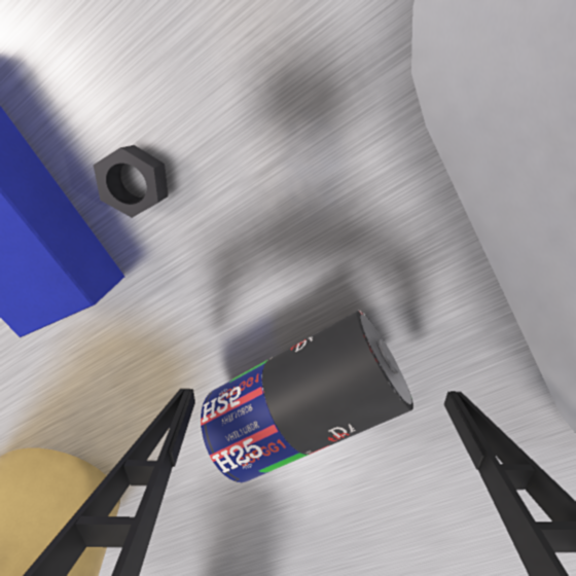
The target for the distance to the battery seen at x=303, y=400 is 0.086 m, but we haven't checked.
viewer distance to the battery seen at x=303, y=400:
0.097 m
